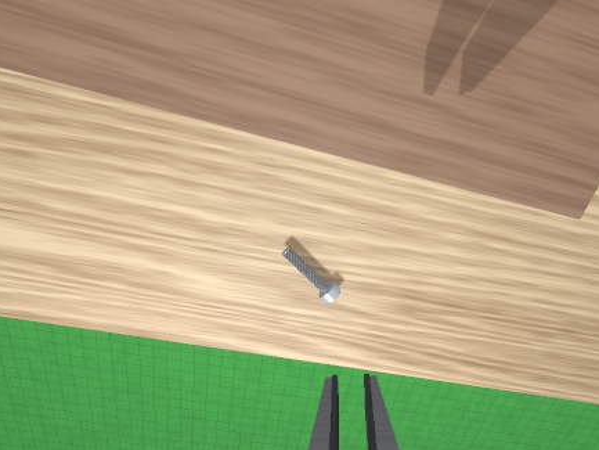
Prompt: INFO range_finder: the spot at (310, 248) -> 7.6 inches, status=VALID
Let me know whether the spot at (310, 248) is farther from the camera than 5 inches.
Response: Yes

